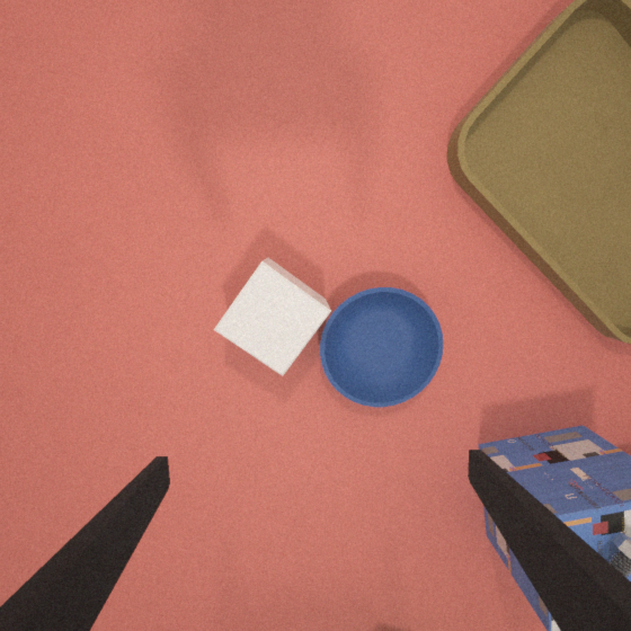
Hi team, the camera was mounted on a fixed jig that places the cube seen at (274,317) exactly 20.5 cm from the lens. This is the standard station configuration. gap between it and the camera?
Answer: 20.5 cm
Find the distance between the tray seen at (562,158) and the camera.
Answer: ~23.8 cm
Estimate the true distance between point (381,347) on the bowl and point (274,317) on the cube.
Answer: ~8.6 cm
